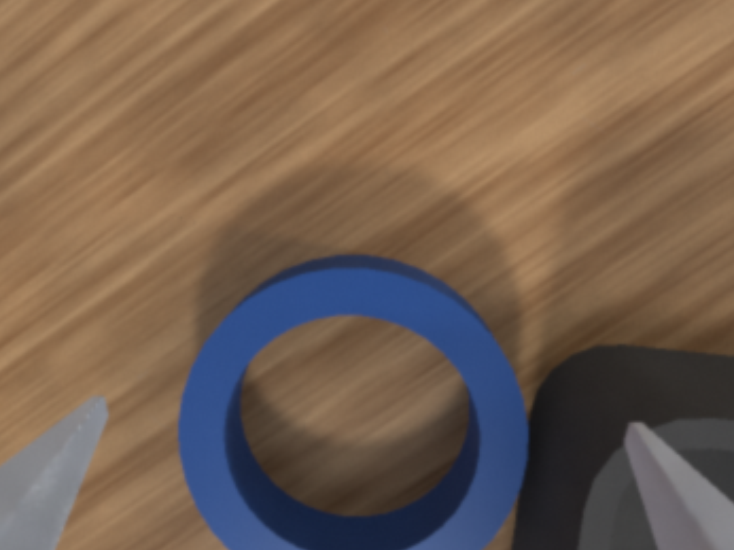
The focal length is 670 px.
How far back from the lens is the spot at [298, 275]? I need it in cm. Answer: 19.2
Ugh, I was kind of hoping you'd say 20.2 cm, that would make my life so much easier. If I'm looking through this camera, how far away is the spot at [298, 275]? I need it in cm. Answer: 19.2
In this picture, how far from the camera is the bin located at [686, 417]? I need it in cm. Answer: 16.2
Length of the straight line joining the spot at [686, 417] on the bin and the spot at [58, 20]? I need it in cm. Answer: 21
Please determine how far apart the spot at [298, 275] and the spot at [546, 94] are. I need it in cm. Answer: 9.4
